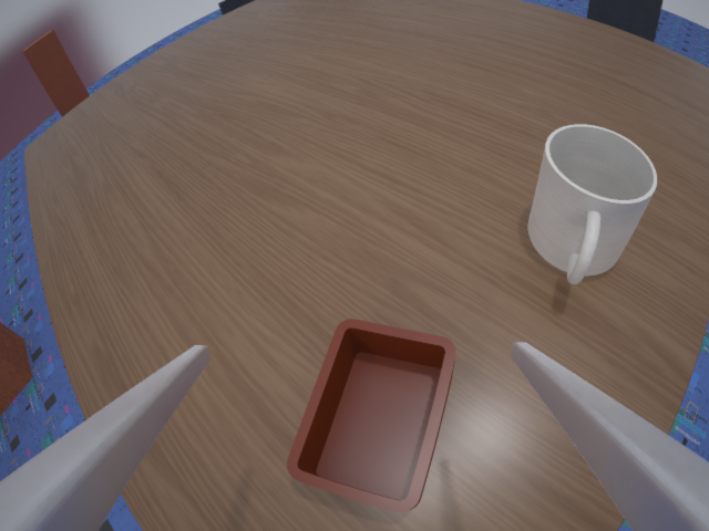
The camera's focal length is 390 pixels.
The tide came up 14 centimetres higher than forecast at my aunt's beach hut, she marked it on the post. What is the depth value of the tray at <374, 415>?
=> ~24.8 centimetres
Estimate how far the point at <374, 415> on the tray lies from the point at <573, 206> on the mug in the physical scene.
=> ~19.9 centimetres
